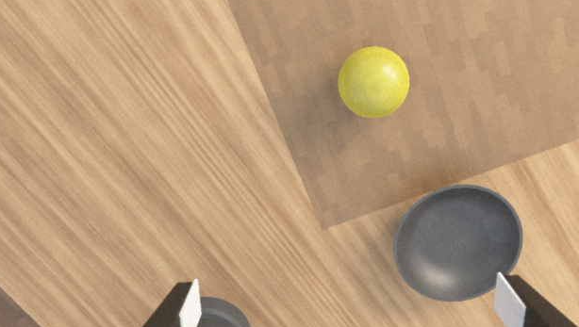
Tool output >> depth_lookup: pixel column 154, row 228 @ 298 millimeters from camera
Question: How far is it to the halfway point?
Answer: 149 millimeters.

